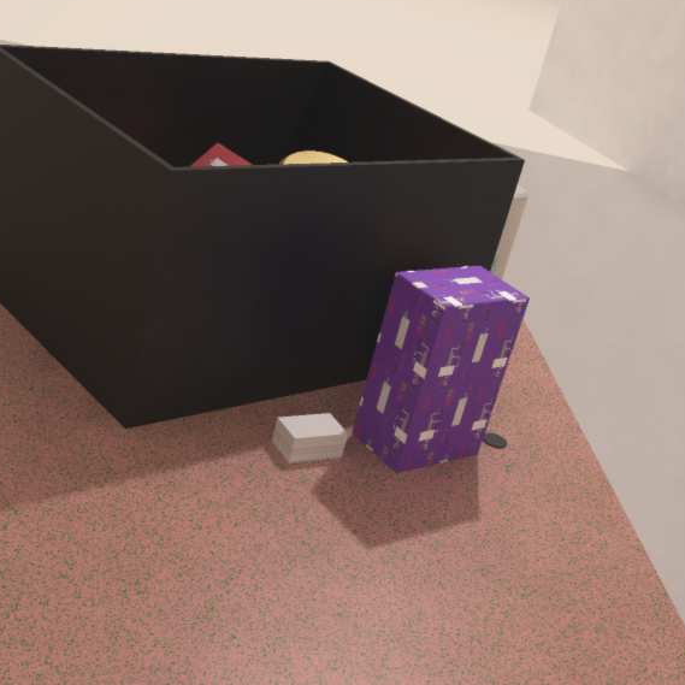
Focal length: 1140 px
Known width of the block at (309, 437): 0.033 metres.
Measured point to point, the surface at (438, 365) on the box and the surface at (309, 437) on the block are 0.106 metres apart.
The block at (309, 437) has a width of 0.033 metres.
